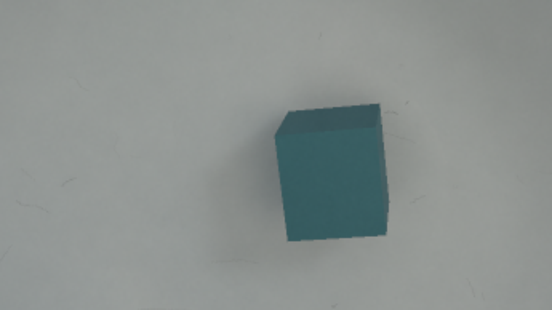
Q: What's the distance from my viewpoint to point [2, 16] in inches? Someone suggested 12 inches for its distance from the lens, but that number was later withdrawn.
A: 9.2 inches
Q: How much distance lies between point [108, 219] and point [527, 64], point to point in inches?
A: 5 inches
